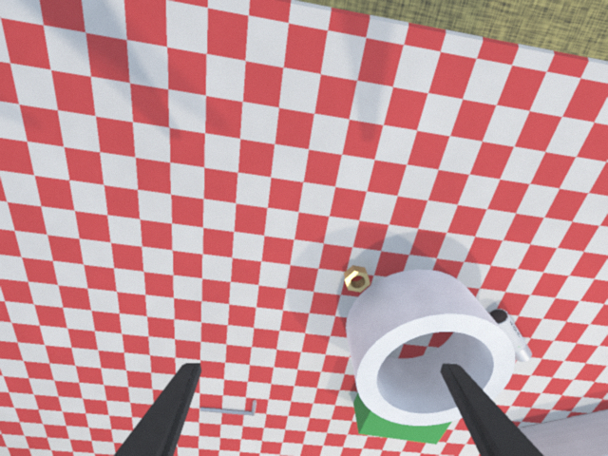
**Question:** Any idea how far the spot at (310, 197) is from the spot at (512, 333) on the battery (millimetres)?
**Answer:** 186 millimetres

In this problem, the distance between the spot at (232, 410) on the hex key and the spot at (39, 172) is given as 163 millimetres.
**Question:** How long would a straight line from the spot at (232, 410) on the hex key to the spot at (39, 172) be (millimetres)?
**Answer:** 163 millimetres

